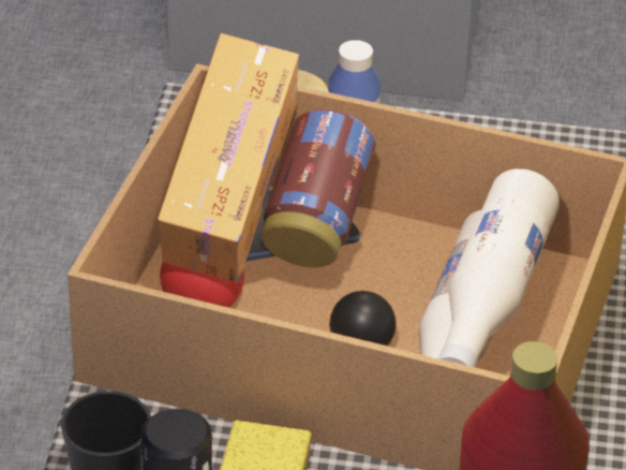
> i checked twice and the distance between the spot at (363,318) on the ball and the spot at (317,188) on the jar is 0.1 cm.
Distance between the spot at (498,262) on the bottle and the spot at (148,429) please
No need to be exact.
0.3 metres
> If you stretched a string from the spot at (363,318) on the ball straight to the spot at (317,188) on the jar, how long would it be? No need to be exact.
About 0.1 metres, going by the photo. Is 0.1 cm a typo?
